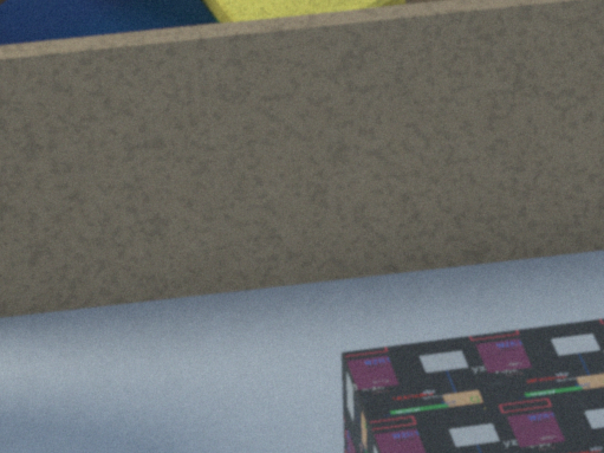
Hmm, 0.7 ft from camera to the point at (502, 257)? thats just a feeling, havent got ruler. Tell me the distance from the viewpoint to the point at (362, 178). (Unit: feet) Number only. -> 5.1
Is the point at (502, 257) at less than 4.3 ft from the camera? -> No
